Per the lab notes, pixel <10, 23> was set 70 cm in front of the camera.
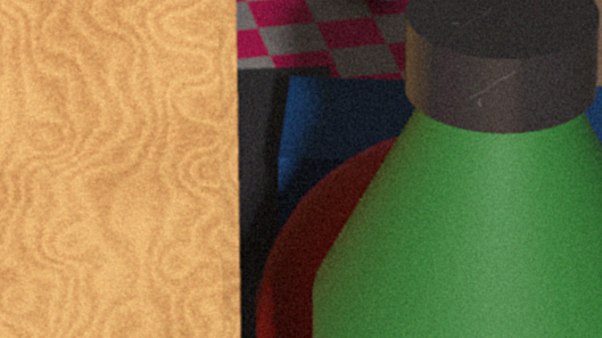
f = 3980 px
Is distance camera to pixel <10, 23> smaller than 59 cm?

No

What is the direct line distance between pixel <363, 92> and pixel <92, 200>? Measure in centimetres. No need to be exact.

About 20 cm

